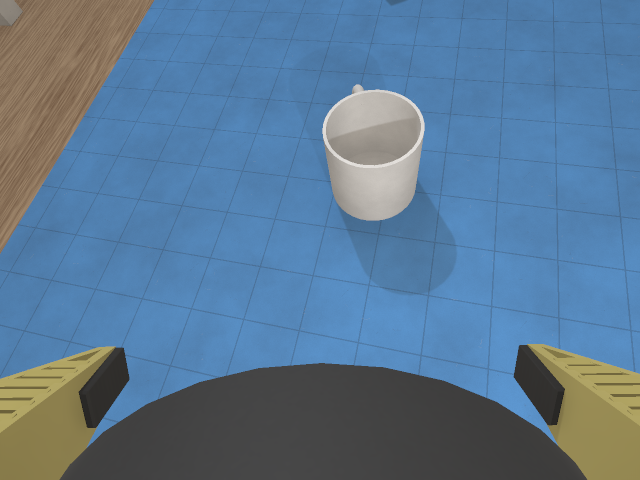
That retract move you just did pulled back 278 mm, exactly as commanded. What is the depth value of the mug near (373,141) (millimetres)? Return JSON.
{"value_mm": 433}

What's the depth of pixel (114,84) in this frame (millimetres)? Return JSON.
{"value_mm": 558}

